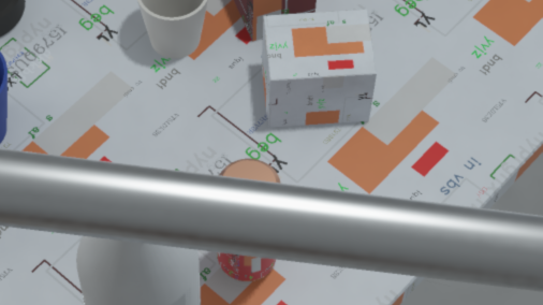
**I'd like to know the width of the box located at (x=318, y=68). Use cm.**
10 centimetres

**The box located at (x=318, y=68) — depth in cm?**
130 centimetres

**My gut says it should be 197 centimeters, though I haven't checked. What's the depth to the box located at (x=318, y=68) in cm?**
130 centimetres

